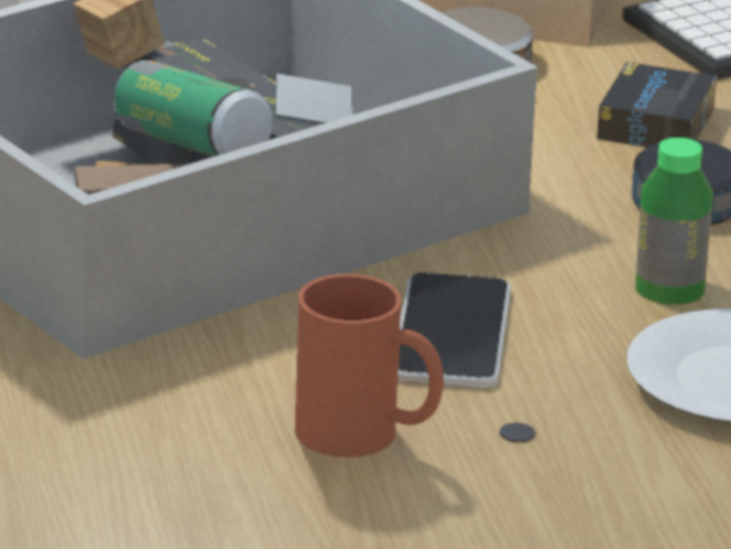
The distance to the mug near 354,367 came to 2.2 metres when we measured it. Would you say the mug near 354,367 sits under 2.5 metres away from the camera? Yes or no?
Yes.
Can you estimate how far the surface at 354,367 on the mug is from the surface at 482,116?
About 0.3 metres.
